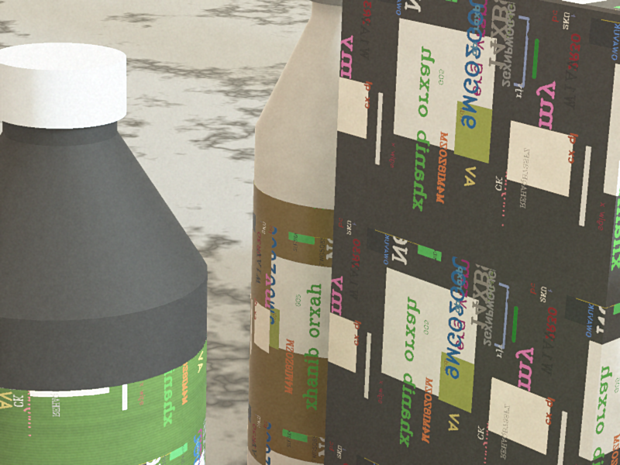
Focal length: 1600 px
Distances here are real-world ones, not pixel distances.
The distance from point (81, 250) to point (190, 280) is 29 mm.
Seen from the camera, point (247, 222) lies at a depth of 799 mm.
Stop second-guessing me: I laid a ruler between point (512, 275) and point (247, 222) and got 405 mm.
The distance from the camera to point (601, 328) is 385 mm.
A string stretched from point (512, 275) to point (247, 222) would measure 405 mm.
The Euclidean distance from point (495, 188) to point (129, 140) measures 565 mm.
